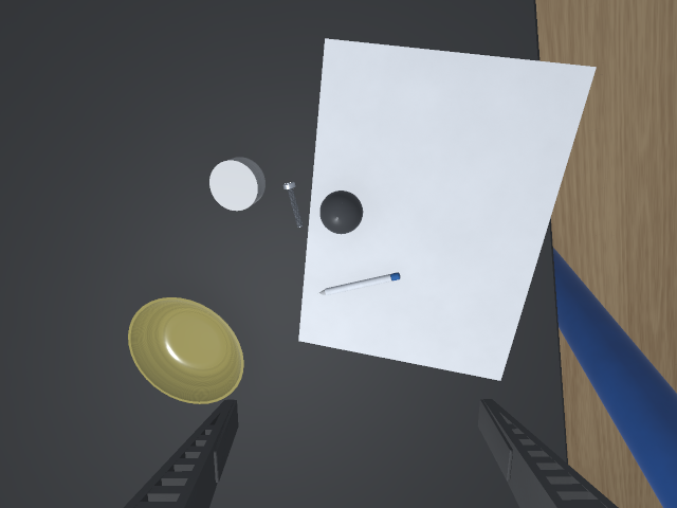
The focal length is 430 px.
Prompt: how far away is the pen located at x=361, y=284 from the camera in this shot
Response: 431 mm

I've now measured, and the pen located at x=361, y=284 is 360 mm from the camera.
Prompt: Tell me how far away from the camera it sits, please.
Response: 360 mm

